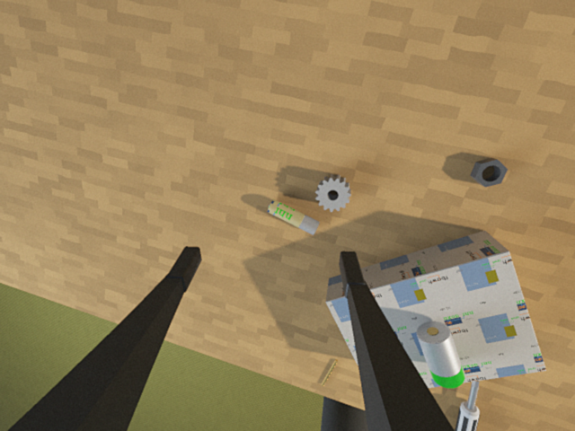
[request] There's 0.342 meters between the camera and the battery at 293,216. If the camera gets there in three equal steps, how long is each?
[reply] That comes to 0.114 meters.
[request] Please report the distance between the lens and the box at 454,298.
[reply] That's 0.296 meters.
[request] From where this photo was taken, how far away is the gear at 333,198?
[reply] The camera is 0.325 meters from the gear at 333,198.
